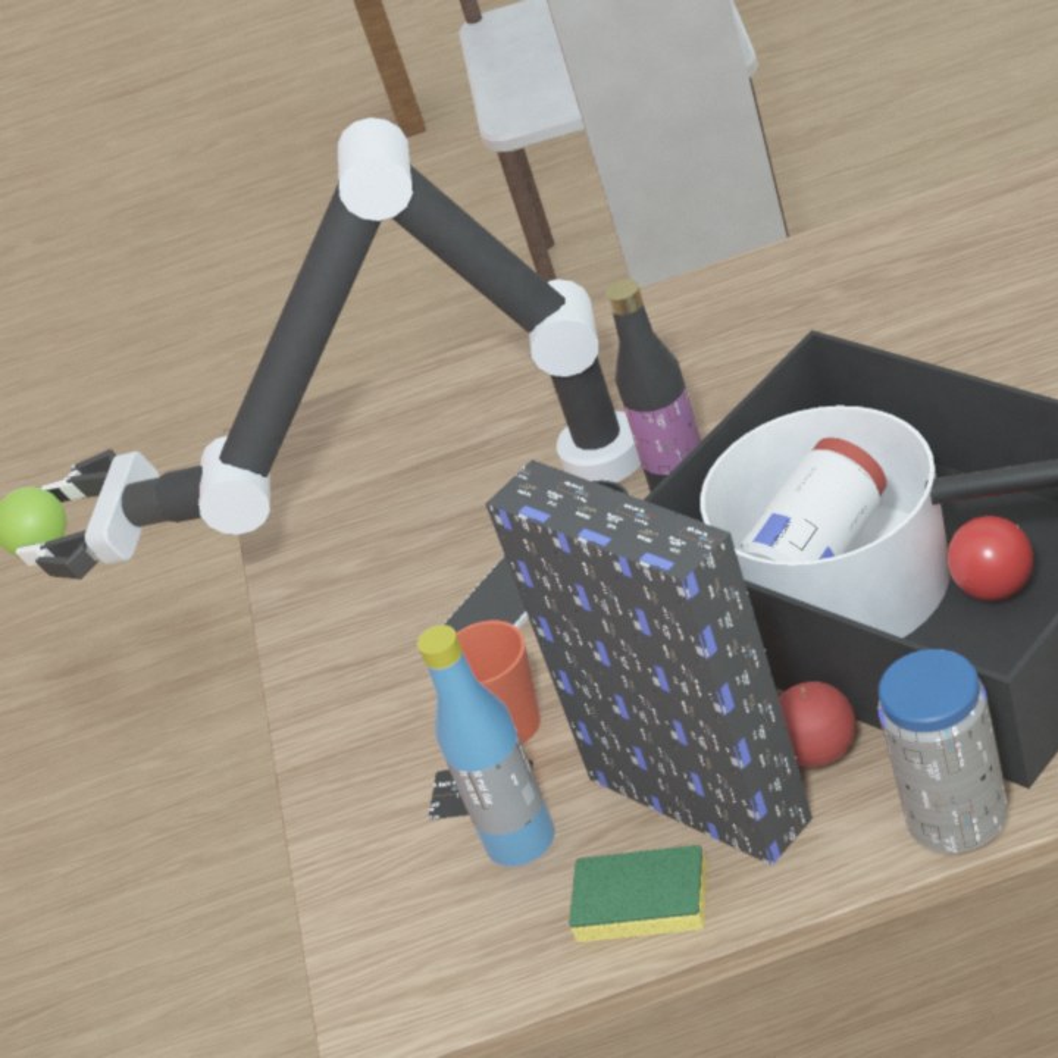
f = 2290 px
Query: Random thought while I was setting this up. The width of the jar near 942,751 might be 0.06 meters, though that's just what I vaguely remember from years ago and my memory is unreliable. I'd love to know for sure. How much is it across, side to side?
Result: In reality, the jar near 942,751 is 0.08 meters wide.
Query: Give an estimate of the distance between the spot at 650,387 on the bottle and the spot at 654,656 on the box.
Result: Measured in 3D, the distance from the spot at 650,387 on the bottle to the spot at 654,656 on the box is 0.42 meters.
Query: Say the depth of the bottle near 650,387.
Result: Seen from the camera, the bottle near 650,387 lies at a depth of 2.04 meters.
